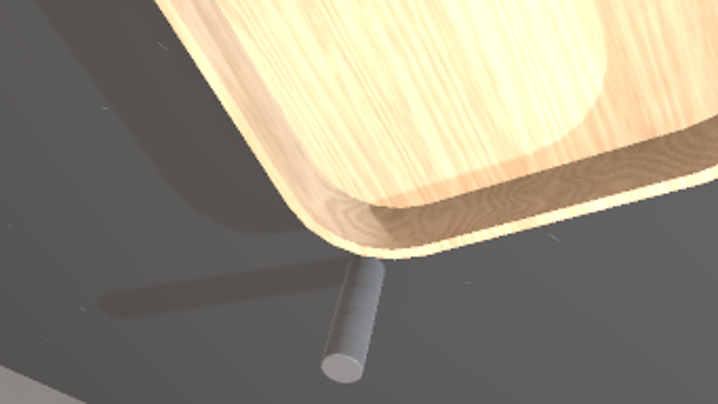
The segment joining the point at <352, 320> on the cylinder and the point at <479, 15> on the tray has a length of 16.5 centimetres.
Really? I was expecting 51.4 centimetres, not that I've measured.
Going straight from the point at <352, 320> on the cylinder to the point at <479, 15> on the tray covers 16.5 centimetres.
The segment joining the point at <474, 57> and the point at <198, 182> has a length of 17.3 centimetres.
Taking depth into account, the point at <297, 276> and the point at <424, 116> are 14.1 centimetres apart.
